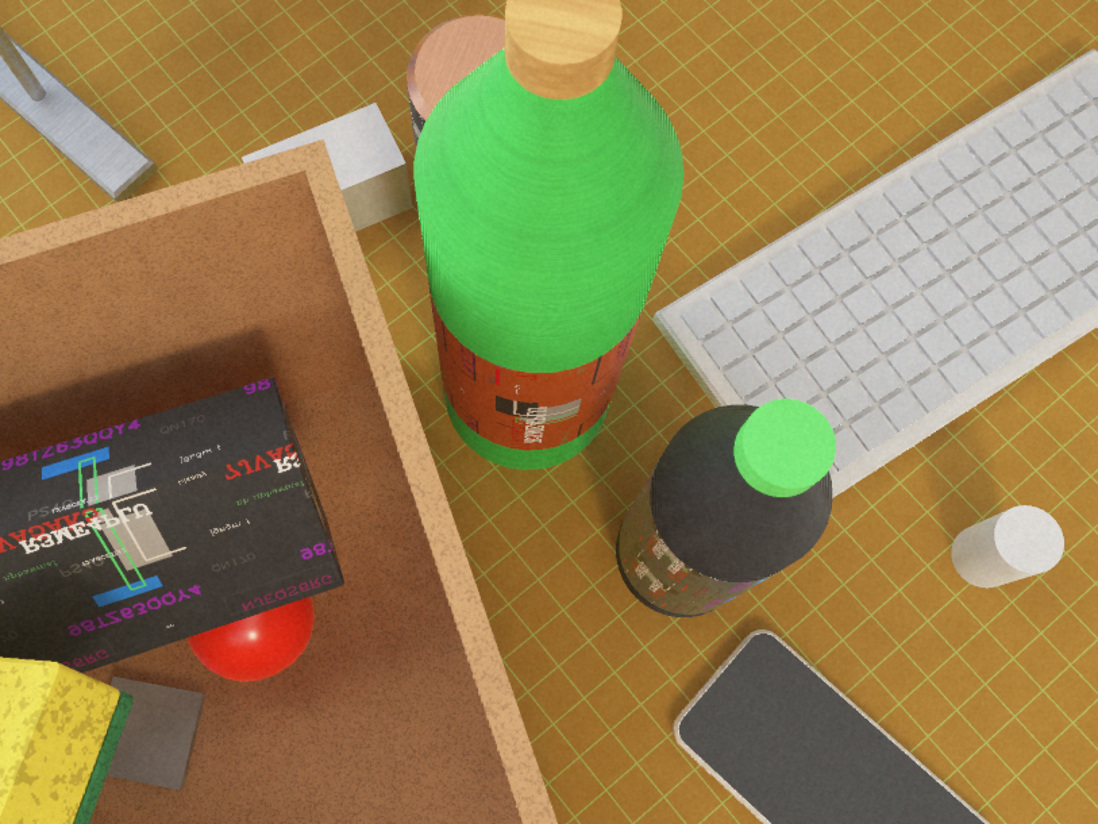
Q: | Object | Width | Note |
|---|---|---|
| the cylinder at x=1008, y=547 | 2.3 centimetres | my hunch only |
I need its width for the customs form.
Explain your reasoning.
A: Distance ≈ 50.4 cm
Edge pixels: (997, 515), (1017, 578)
Span in the image = √((1017 - 997)² + (578 - 515)²) = 66 px
Focal length ≈ 1090 px
Real span = distance × span in the image / focal length = 50.4 × 66 / 1090 = 3.1 cm
